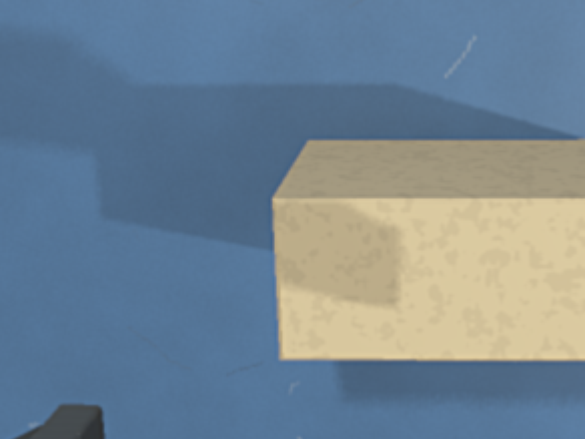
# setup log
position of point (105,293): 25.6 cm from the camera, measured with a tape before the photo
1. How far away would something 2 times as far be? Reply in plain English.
It works out to 51.2 cm.
